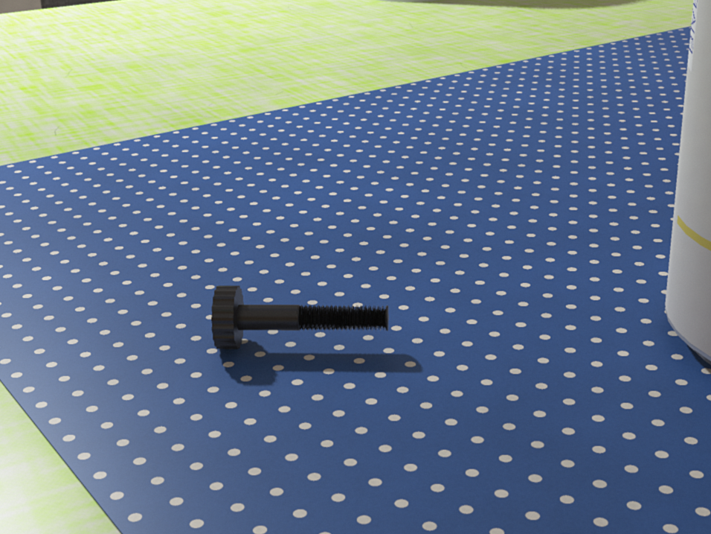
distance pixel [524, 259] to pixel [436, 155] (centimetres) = 9.5
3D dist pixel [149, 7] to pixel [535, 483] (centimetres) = 53.9
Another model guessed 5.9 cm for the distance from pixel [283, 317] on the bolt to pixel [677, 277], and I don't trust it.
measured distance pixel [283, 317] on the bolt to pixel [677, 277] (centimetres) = 8.6
